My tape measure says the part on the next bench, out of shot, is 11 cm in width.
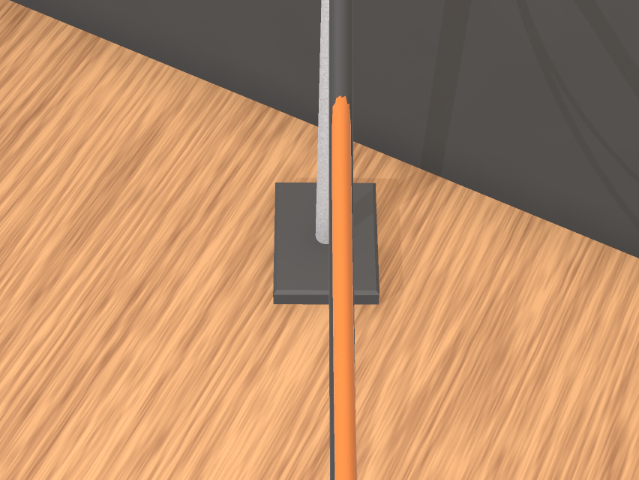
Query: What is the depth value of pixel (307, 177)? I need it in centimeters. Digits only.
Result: 73.6
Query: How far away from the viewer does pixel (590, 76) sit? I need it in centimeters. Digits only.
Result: 61
